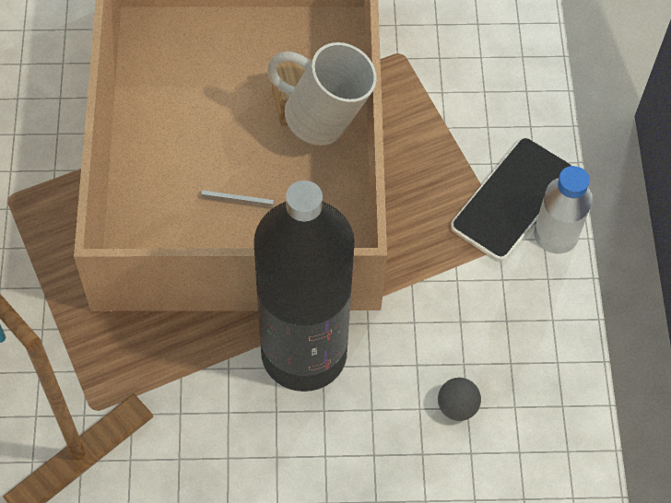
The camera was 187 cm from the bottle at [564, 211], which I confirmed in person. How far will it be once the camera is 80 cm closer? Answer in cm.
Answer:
It works out to 107 cm.
